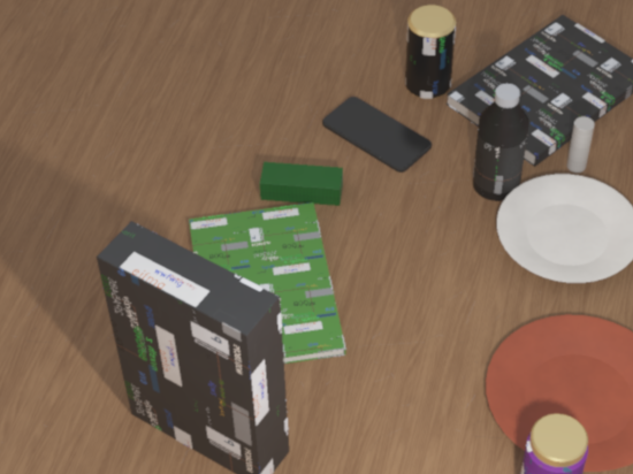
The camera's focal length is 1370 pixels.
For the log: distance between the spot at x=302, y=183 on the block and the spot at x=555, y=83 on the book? 0.41 m
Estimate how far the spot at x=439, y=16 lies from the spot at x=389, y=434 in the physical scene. 0.61 m
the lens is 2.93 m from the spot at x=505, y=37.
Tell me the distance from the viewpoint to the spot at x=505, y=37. 2.93 m
